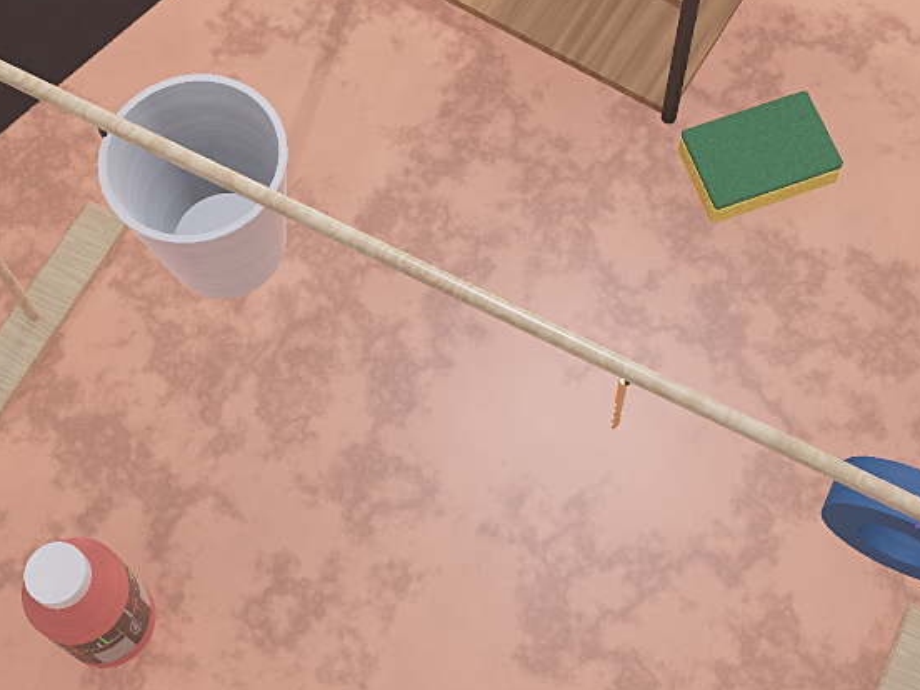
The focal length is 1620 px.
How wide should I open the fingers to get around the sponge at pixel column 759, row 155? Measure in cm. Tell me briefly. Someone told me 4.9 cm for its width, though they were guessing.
Maybe 6.2 cm.
